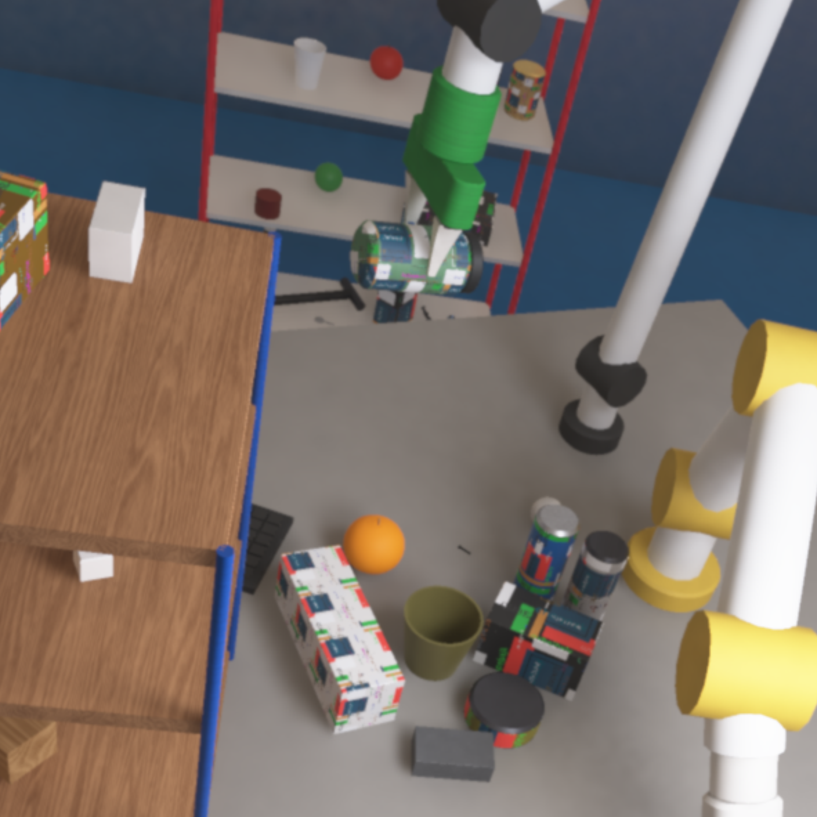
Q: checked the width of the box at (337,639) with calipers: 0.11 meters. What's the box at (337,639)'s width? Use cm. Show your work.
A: Actual size = 11.0 cm (your figure)
Answer: 11.0 cm
